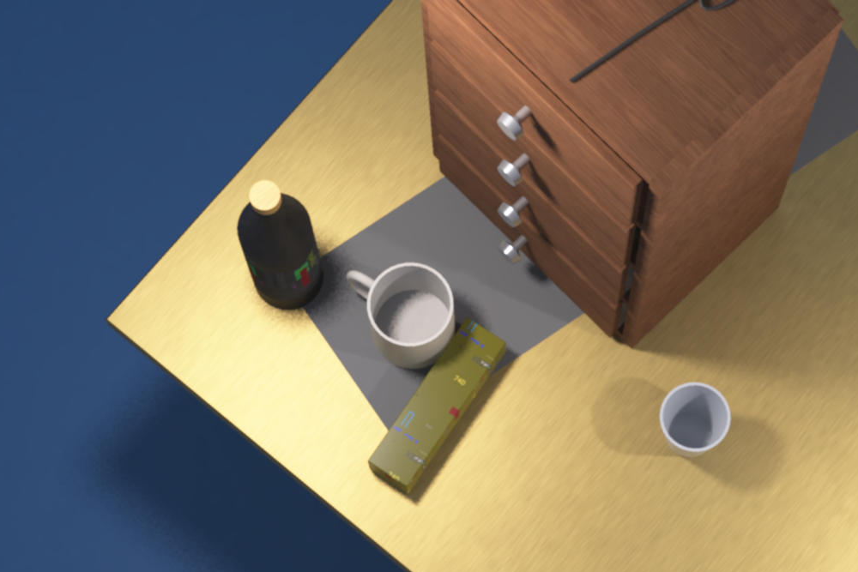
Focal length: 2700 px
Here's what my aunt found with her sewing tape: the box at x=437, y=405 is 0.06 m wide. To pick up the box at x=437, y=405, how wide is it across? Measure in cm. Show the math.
Real size = 6.0 cm, as given
So the width is 6.0 cm.
